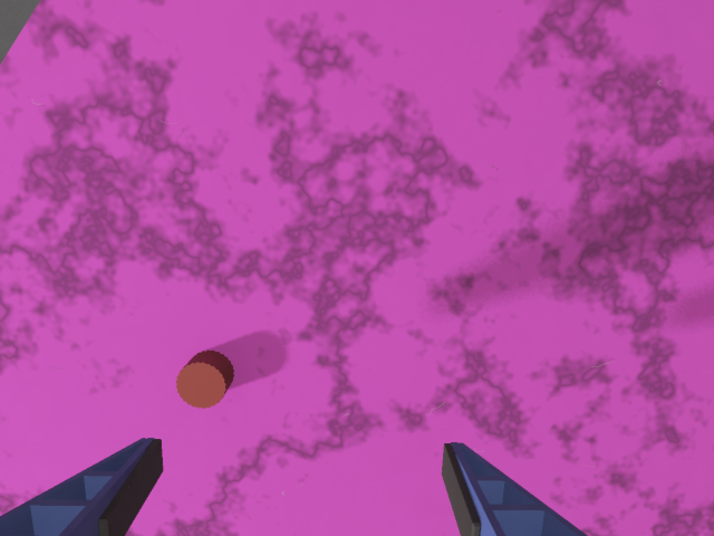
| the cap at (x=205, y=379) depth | 17.1 cm |
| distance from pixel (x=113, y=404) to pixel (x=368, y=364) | 10.5 cm |
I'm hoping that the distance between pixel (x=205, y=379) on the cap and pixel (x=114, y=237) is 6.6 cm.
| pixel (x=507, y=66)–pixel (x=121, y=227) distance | 15.1 cm |
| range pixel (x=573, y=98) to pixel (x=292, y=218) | 10.8 cm |
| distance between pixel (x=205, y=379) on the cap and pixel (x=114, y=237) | 6.3 cm |
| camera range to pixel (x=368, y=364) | 18.2 cm |
